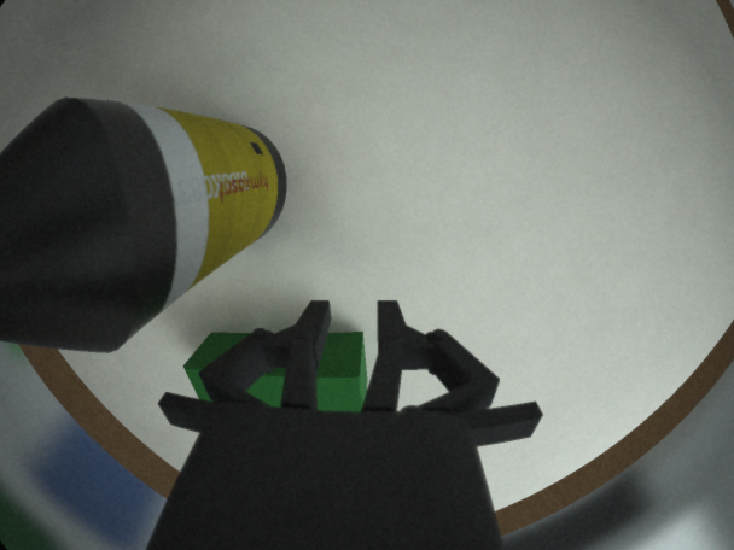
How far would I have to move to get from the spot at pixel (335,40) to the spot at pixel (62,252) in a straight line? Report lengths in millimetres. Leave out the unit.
147

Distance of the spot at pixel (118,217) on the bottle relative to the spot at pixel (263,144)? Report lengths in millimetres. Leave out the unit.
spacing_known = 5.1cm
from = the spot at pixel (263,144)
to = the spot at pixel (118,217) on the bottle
51

